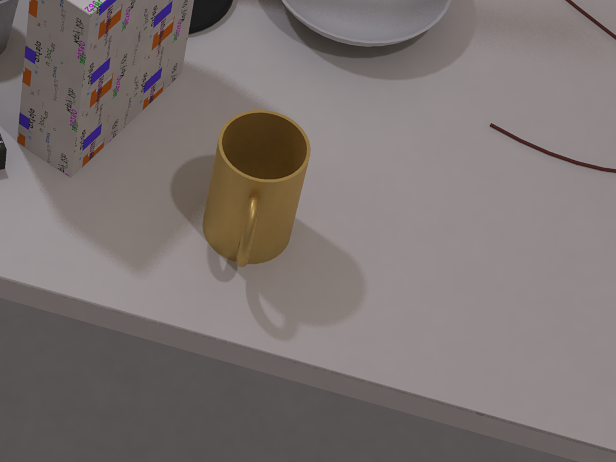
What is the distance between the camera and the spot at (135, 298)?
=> ~2.02 meters.
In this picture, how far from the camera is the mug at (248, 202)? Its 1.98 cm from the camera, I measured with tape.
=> That 1.98 cm doesn't fit this picture. I'd estimate 1.98 meters.
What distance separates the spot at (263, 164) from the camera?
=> ~2.07 meters.
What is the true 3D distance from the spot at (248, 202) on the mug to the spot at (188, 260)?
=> ~0.1 meters.
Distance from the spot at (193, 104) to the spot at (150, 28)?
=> ~0.13 meters.
